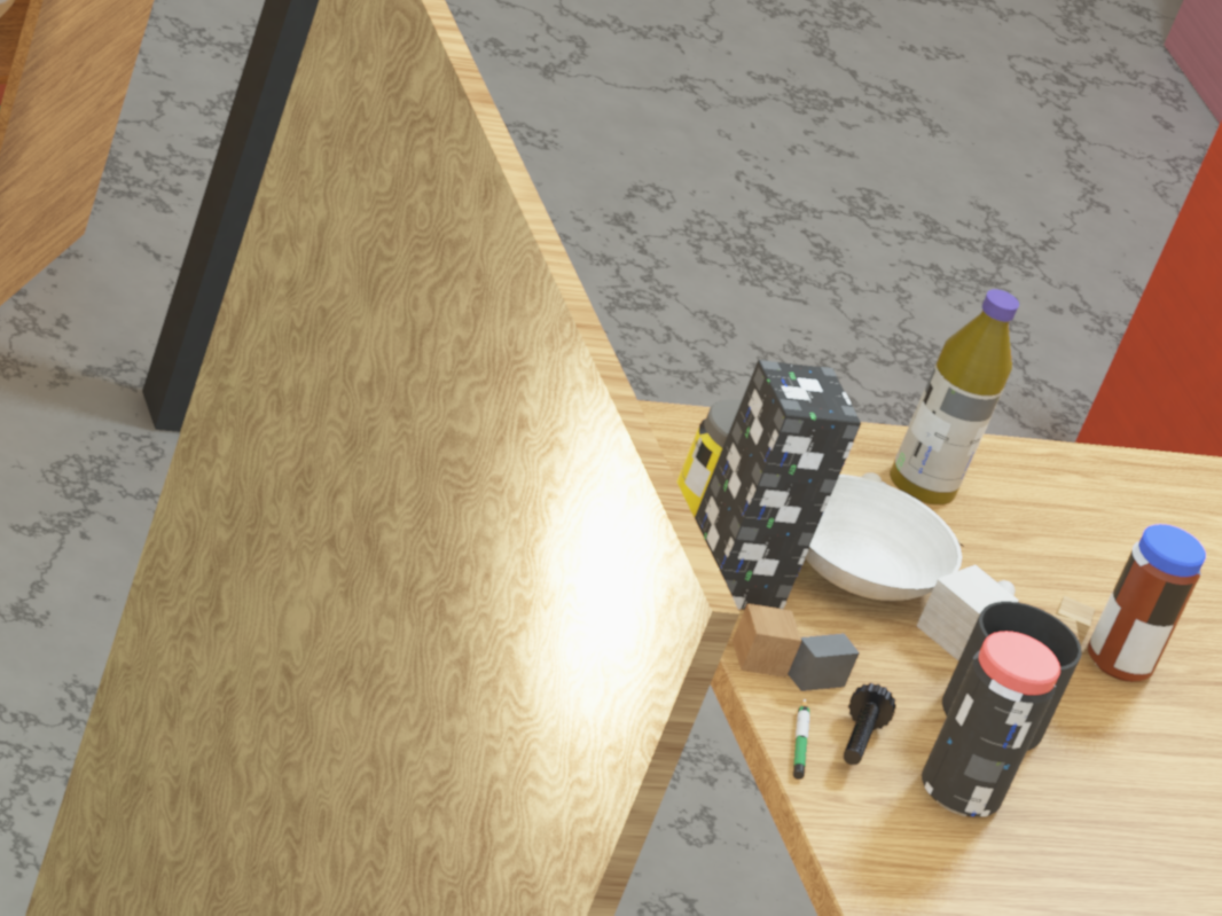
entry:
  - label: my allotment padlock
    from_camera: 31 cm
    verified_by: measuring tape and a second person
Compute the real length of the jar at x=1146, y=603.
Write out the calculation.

Depth ~ 383.2 cm
Edge pixels: (1111, 675), (1182, 529)
Apparent size = sqrt((1182 - 1111)**2 + (675 - 529)**2) = 162 px
Focal length ~ 4480 px
Physical size = depth * apparent size / focal length = 383.2 * 162 / 4480 = 13.9 cm
